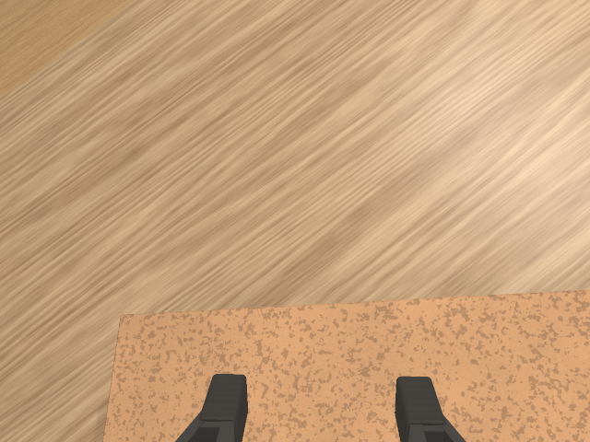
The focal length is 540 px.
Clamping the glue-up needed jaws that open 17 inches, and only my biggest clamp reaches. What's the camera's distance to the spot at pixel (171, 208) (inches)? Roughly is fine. 12
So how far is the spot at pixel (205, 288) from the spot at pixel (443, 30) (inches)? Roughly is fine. 8
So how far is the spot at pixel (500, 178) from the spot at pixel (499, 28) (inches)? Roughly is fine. 4
